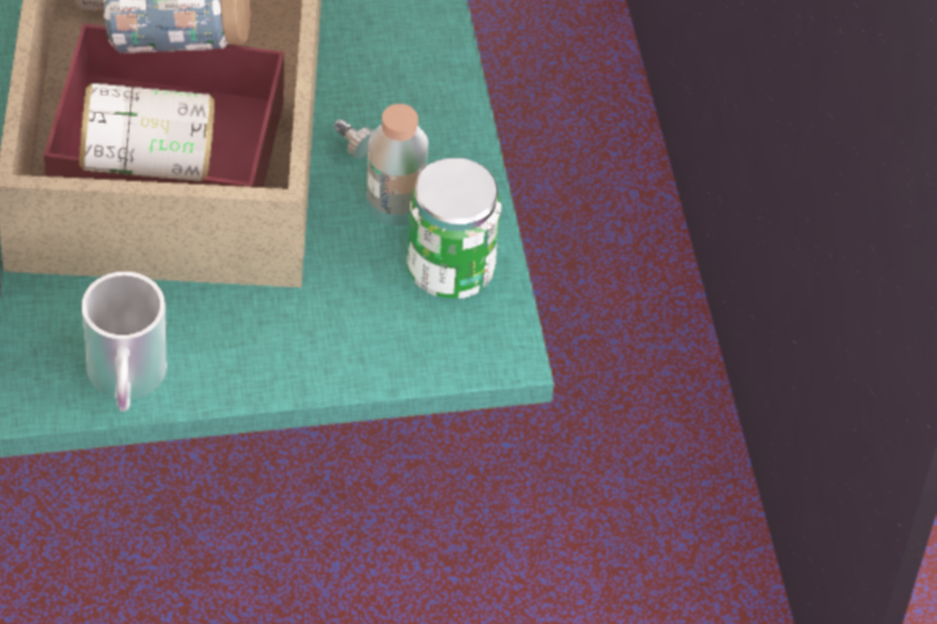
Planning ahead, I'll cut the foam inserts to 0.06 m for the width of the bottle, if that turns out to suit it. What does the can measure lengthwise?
Along its longest axis, the can measures 0.11 m.
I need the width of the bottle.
The span of the bottle from edge to edge is 0.05 m.
